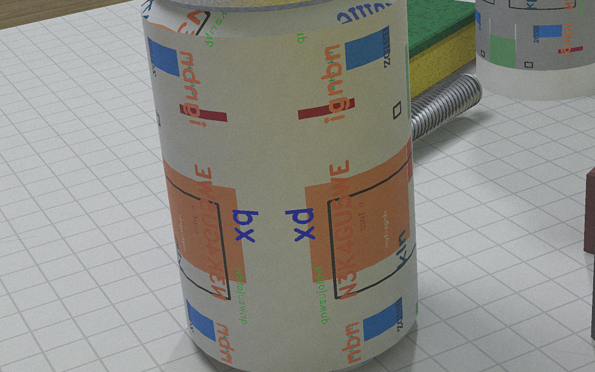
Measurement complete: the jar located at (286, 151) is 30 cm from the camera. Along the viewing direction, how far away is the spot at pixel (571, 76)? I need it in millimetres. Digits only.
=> 514
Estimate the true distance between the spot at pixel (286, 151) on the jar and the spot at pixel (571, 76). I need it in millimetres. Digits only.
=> 253
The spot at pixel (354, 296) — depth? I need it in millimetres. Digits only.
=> 325
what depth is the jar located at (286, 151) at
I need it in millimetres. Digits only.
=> 300
